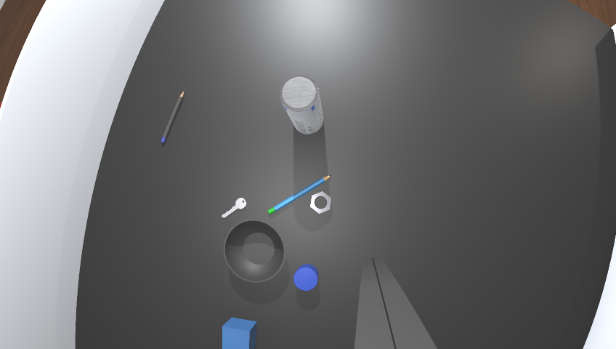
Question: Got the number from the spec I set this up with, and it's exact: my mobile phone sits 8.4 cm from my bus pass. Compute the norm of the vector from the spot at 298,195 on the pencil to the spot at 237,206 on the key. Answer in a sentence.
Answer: They're about 10.8 cm apart.

